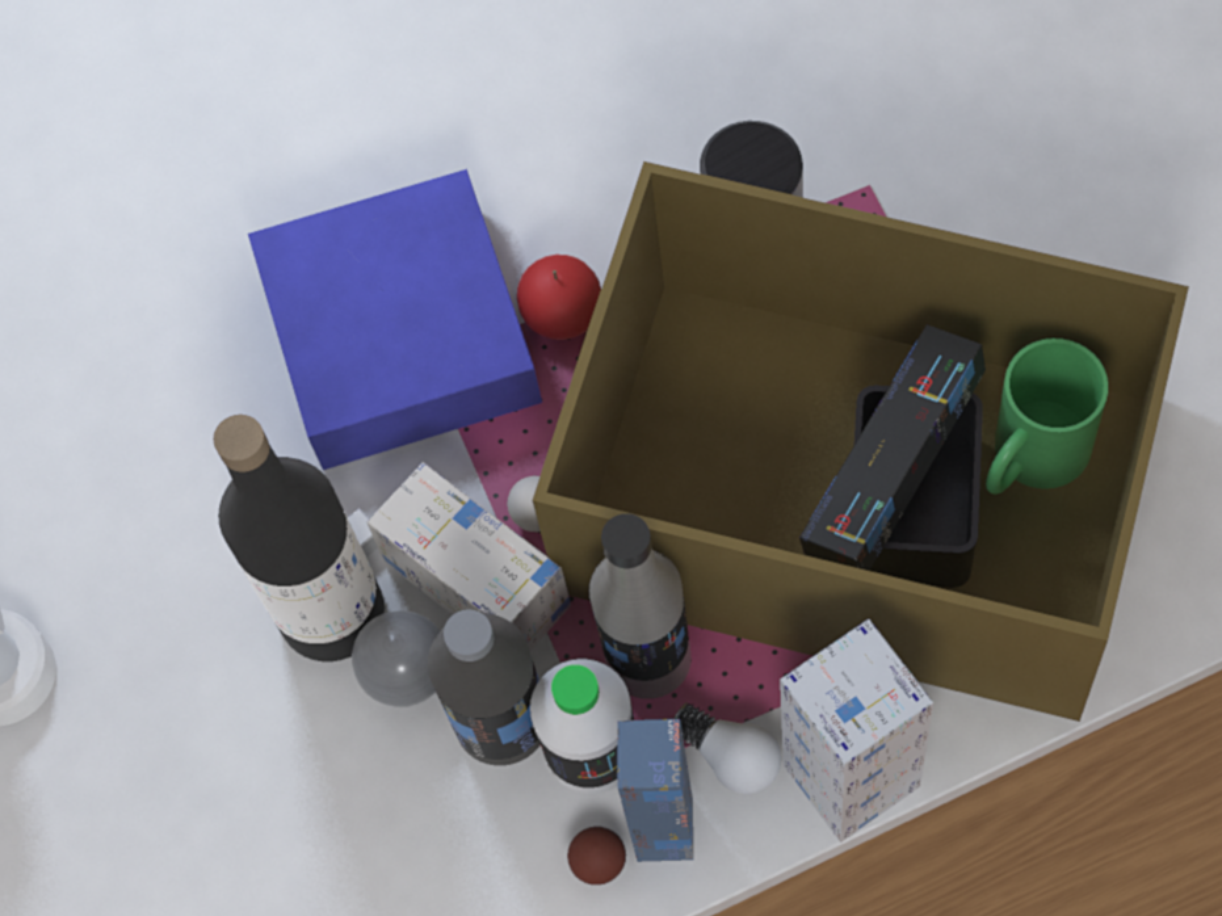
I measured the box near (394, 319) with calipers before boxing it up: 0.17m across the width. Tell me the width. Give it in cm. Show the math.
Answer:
True span ≈ 17.0 cm (your figure)
There's nothing to calculate: the width is 17.0 cm.
